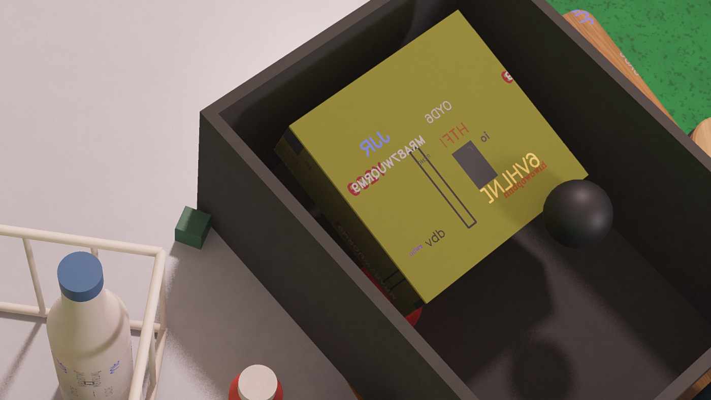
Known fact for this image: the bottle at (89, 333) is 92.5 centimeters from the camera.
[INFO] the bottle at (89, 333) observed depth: 92.5 centimeters
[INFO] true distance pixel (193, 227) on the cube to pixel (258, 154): 8.5 centimeters
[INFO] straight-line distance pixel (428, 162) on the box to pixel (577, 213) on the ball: 12.6 centimeters
